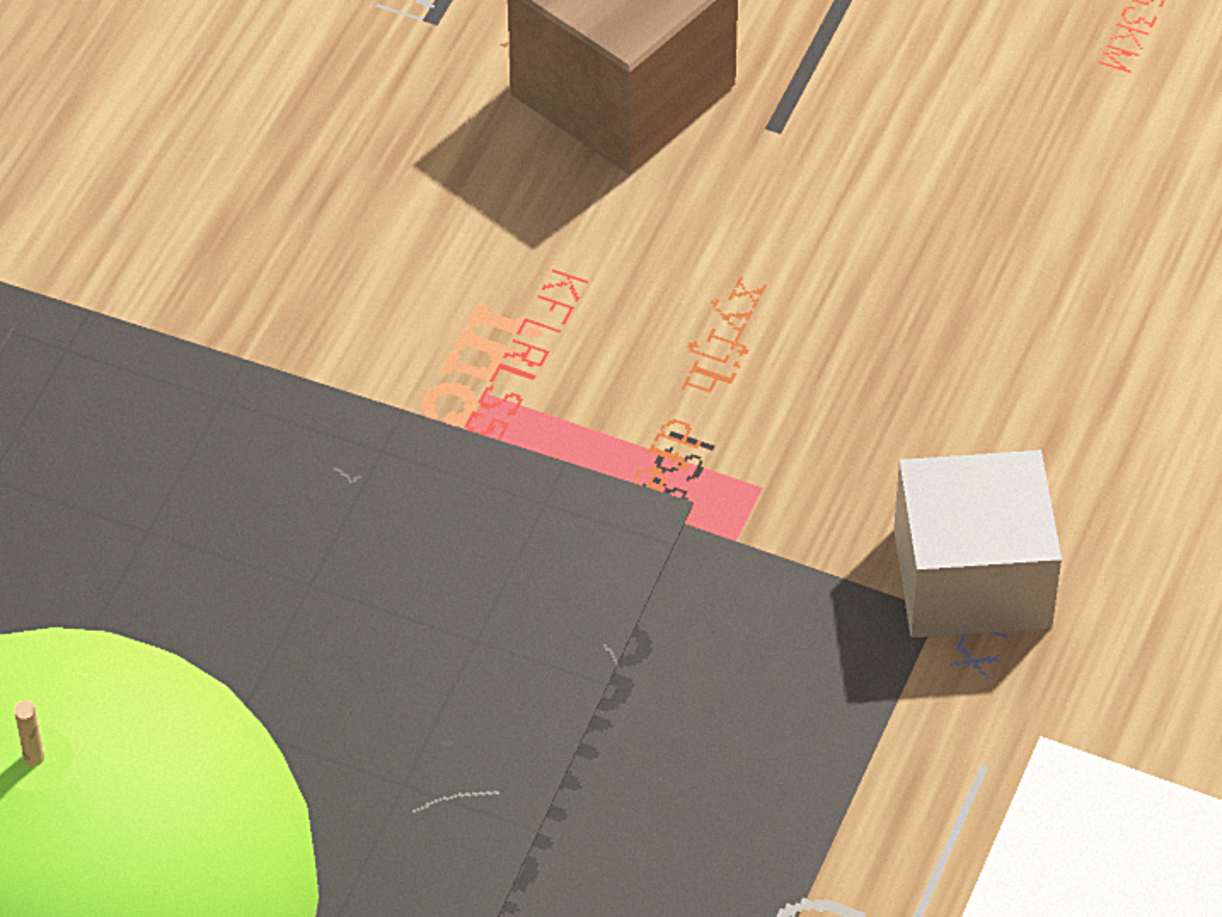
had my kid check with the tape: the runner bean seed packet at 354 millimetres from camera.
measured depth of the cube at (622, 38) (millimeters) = 613
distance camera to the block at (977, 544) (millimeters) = 564
